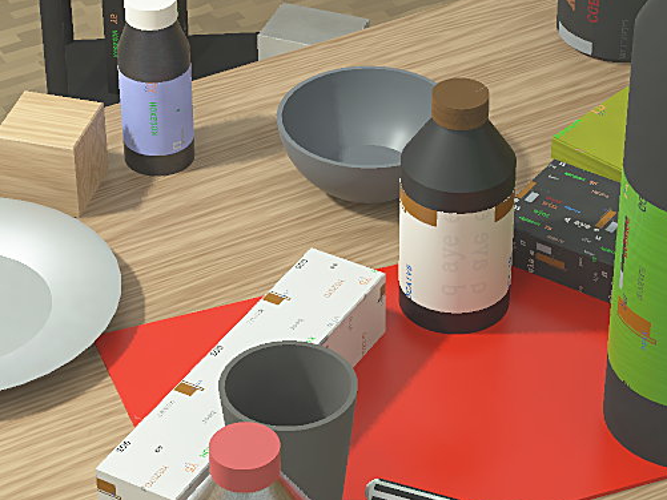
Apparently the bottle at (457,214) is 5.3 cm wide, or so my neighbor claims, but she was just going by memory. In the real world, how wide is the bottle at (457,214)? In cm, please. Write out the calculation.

Distance ≈ 125.5 cm
Edge pixels: (399, 204), (512, 208)
Size in the image = √((512 − 399)² + (208 − 204)²) = 113 px
Focal length ≈ 2380 px
Real size = distance × size in the image / focal length = 125.5 × 113 / 2380 = 6.0 cm
